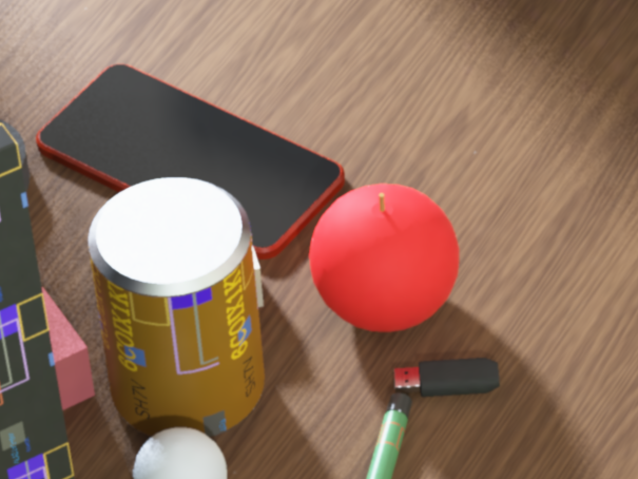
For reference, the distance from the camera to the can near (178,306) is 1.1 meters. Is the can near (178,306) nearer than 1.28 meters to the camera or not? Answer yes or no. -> yes
